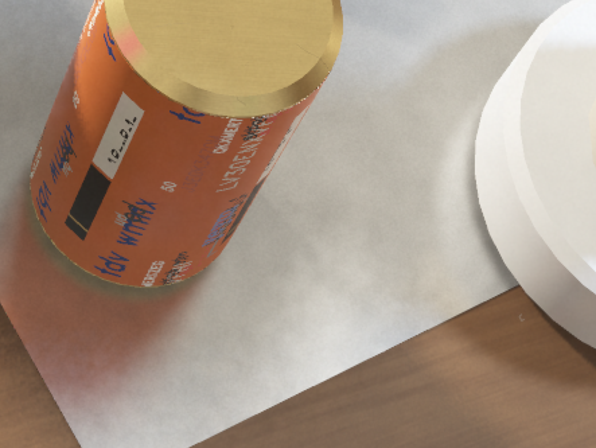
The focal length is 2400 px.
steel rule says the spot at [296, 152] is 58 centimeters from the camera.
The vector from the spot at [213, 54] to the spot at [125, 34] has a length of 2 centimeters.
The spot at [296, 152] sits 58 centimeters from the camera.
